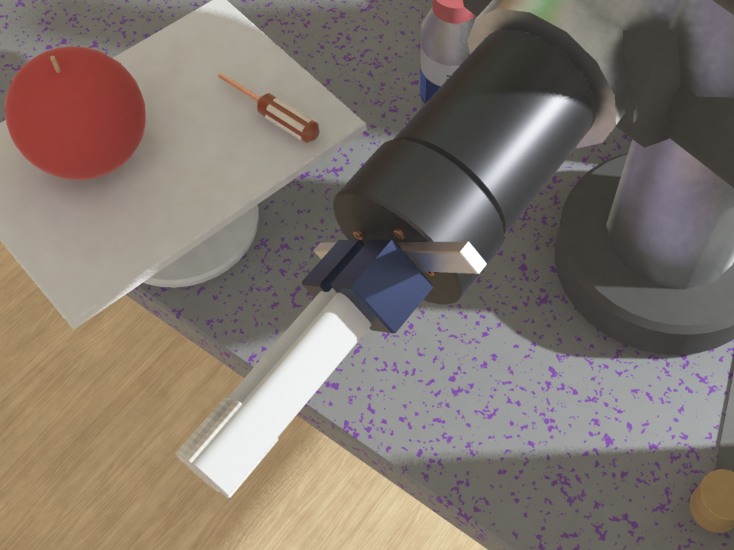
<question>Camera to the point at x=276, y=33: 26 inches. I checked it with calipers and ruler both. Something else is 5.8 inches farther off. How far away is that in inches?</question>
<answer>31.8 inches</answer>
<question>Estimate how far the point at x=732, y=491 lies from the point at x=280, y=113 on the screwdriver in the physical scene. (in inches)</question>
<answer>11.5 inches</answer>
